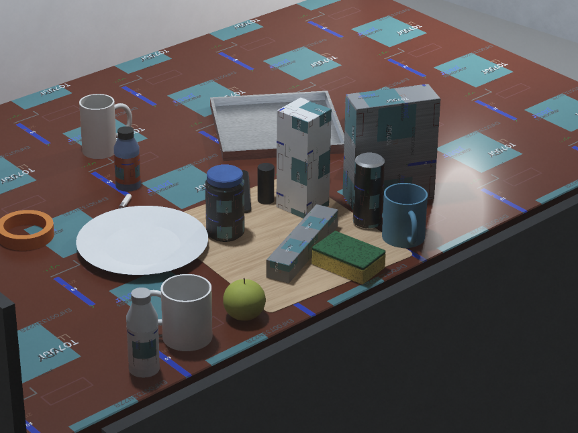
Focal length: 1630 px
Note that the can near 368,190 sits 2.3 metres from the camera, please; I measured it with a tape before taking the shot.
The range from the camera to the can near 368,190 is 2.3 metres.
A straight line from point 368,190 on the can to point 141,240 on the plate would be 0.33 metres long.
